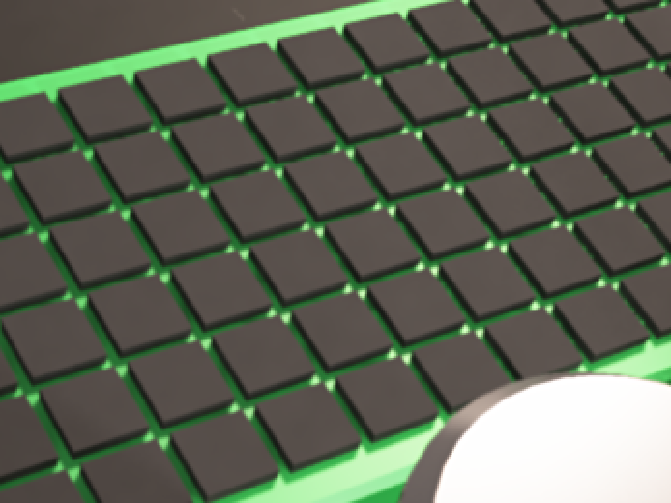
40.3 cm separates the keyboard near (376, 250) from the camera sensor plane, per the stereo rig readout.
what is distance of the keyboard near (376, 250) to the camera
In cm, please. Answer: 40.3 cm.
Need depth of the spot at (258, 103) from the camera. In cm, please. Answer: About 43.1 cm.
